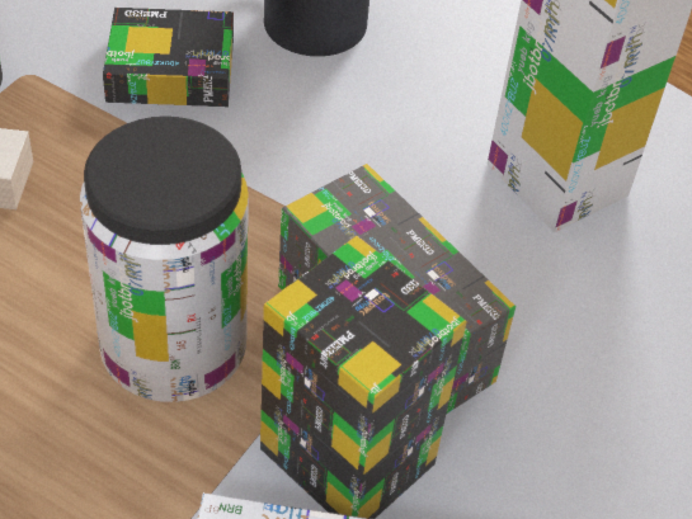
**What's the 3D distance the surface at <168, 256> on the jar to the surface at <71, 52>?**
34.3 centimeters.

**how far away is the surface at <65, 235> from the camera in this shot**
80.6 centimeters.

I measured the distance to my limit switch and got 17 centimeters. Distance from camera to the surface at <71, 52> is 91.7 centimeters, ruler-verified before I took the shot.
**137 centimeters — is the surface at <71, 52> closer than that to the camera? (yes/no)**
Yes.

